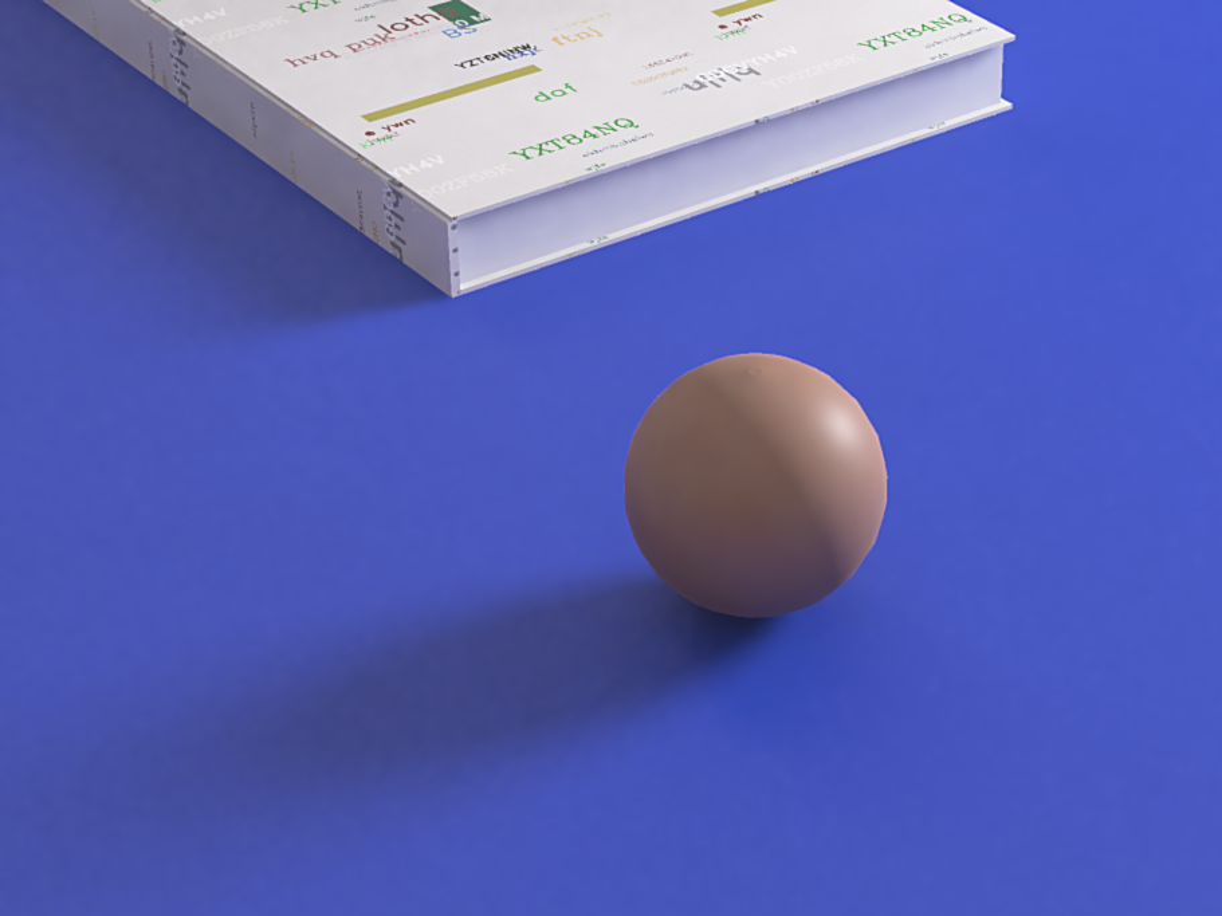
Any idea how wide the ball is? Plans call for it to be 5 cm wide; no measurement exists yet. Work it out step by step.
Distance: about 52.3 cm
Endpoints: (624, 486), (885, 486)
Size in pixels = 885 - 624 = 261 px
Focal length: about 3280 px
Real size = distance * size in pixels / focal length = 52.3 * 261 / 3280 = 4.2 cm
